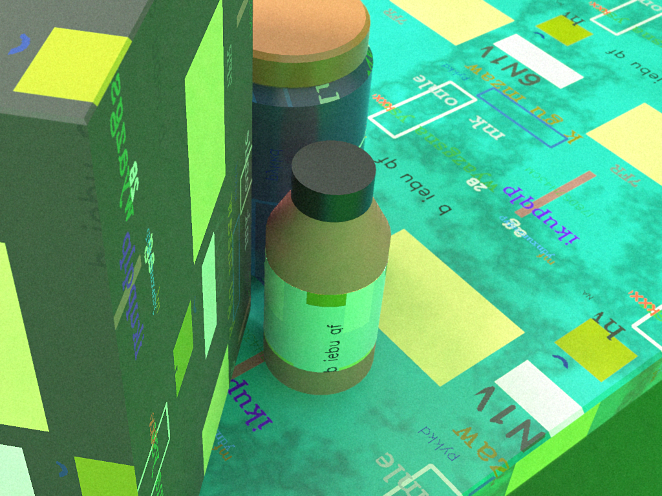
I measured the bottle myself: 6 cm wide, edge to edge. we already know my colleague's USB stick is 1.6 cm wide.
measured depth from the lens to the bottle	47 cm
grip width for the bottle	6 cm
